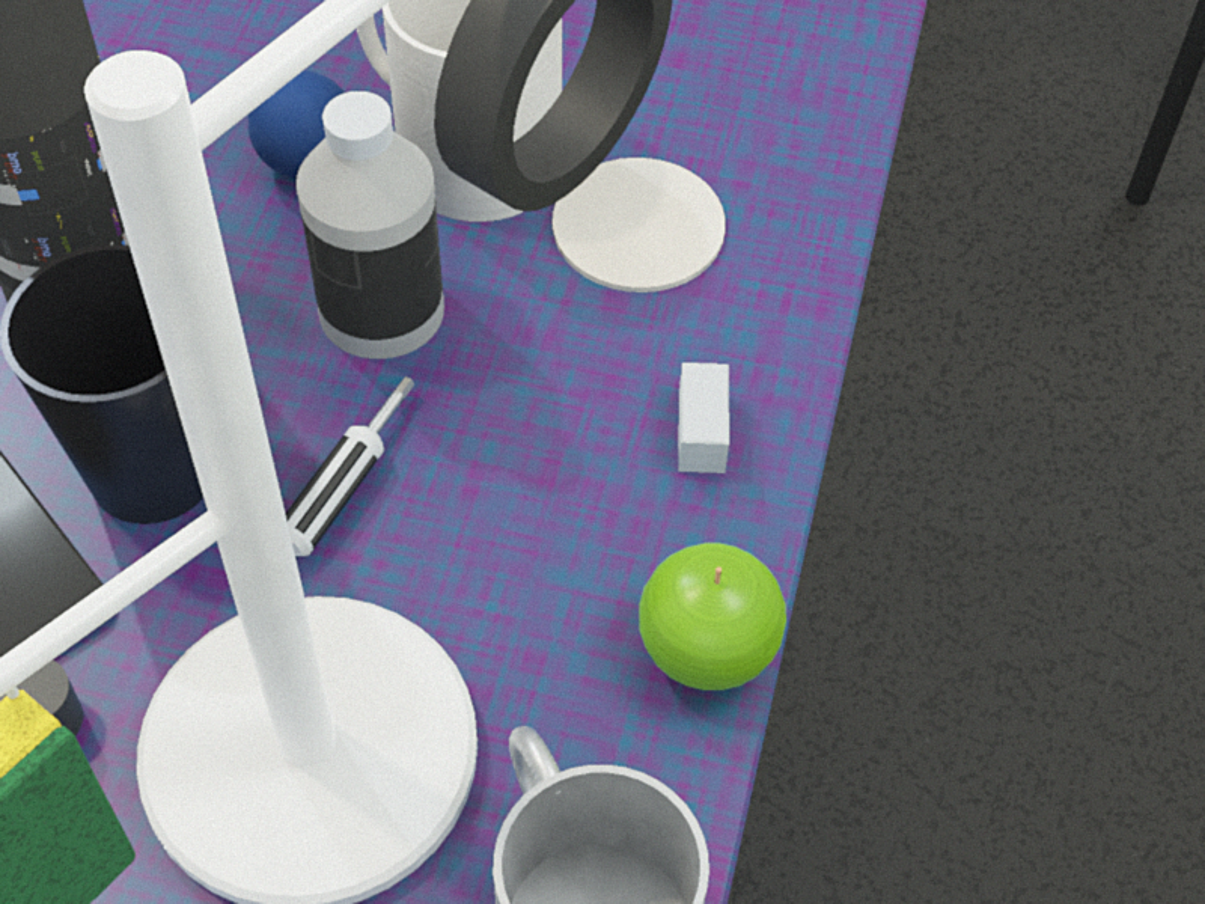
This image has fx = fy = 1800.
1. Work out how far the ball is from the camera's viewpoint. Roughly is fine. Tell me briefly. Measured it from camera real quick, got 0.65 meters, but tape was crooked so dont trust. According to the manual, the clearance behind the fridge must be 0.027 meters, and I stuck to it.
Roughly 0.92 meters.
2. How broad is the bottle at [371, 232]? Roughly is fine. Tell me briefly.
The bottle at [371, 232]: about 0.06 meters.
